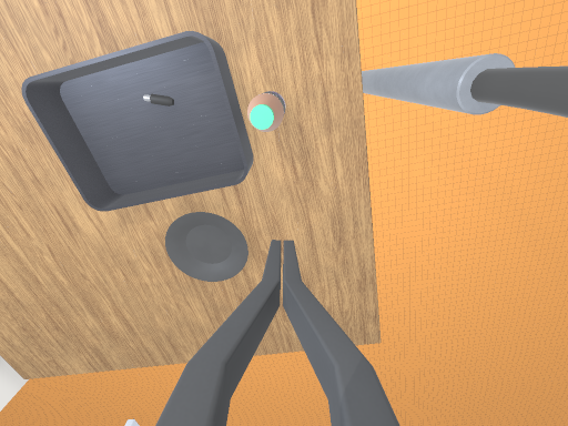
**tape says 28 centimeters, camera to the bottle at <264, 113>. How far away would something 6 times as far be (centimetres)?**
168 centimeters.

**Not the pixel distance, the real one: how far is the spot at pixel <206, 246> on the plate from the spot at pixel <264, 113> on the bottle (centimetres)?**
31 centimeters.

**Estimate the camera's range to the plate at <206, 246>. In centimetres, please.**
50 centimeters.

